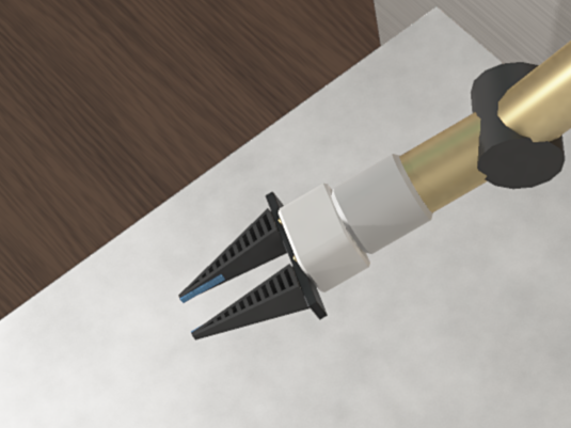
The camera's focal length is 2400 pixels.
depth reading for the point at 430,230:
1.93 m
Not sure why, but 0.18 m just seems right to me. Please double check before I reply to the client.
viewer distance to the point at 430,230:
1.93 m
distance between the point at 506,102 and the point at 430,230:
0.54 m
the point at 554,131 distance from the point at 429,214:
0.1 m
